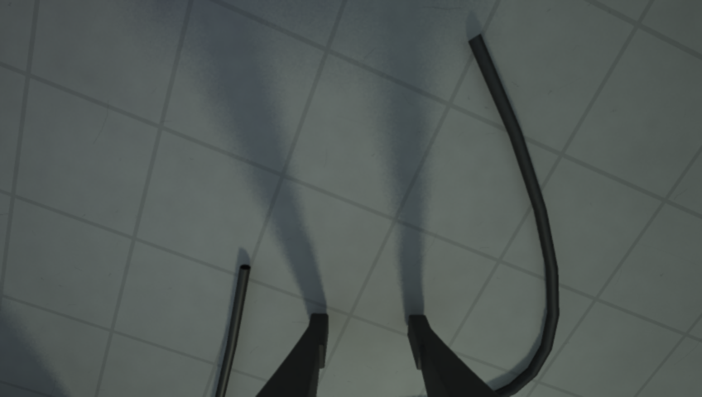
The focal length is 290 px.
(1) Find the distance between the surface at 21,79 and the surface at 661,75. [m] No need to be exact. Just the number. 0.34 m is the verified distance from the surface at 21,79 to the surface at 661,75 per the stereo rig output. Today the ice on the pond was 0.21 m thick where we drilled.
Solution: 0.34
